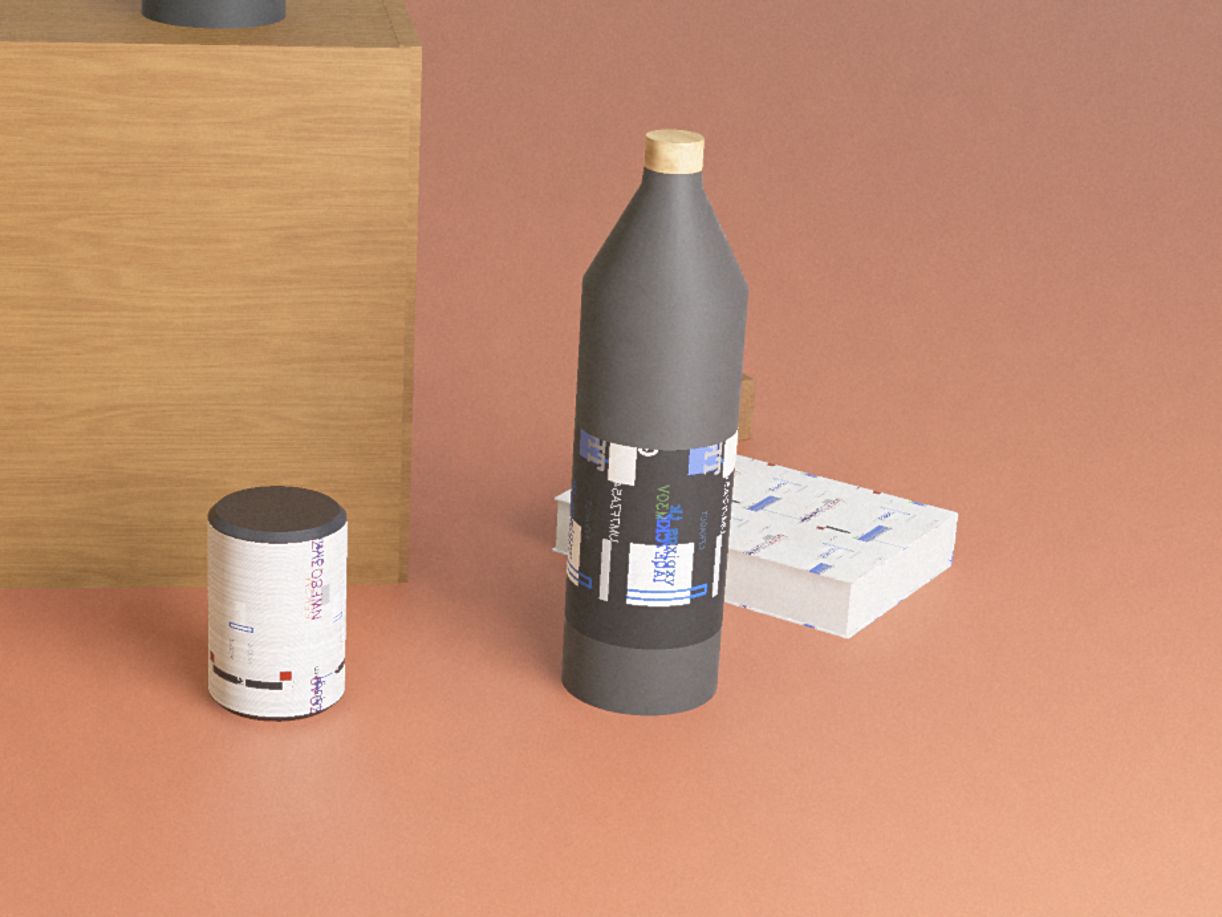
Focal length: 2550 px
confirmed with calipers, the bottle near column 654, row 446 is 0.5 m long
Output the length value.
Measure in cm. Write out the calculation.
Actual span = 50.0 cm, as given
Answer: 50.0 cm
